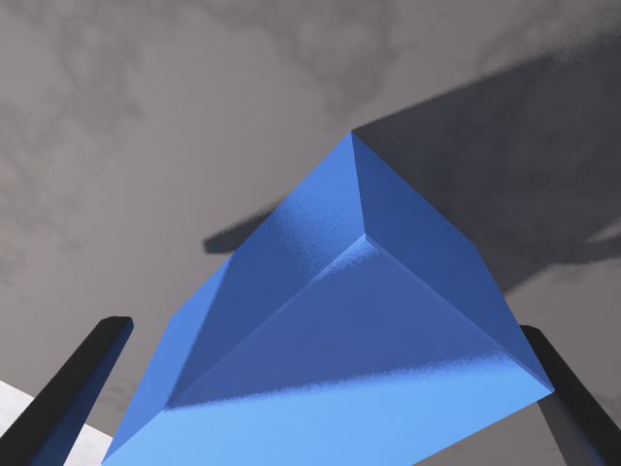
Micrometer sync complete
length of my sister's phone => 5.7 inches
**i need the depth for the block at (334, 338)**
2.3 inches

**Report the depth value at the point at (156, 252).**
4.1 inches

